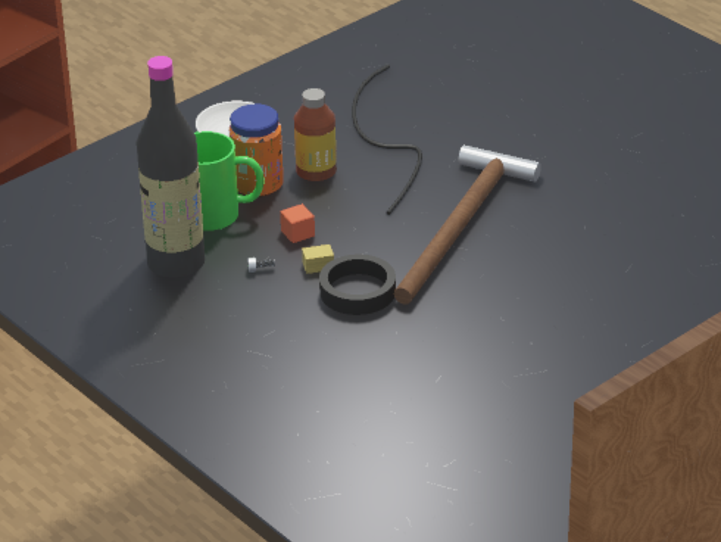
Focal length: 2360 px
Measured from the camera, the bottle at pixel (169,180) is 3 m away.
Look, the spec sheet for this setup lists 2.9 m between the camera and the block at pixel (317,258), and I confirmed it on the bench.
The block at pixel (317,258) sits 2.9 m from the camera.
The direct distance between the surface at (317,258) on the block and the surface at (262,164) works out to 0.2 m.
